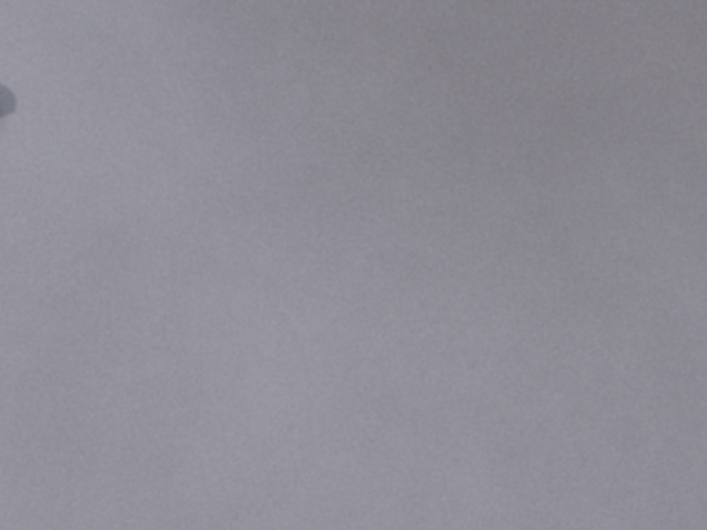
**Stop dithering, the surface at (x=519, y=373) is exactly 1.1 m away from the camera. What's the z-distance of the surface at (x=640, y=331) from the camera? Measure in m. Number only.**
1.107

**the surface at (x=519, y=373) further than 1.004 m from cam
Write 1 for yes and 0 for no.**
1

